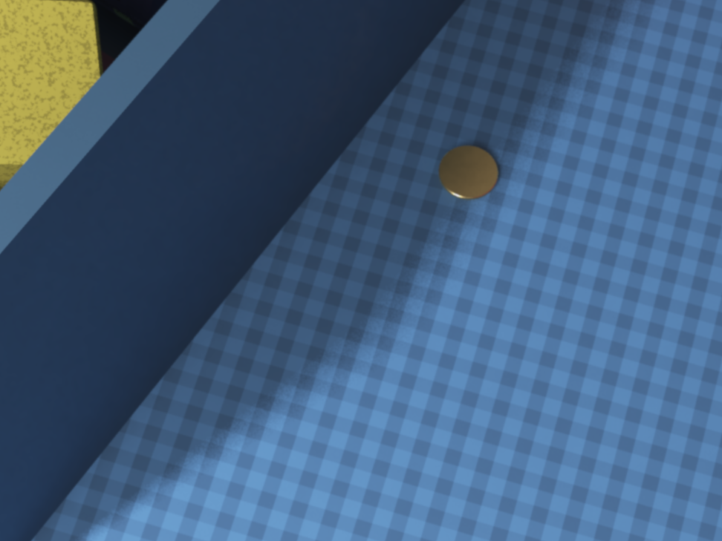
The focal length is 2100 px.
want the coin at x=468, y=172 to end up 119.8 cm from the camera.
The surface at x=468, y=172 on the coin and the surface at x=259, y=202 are 10.5 cm apart.
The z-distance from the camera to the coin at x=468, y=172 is 87.2 cm.
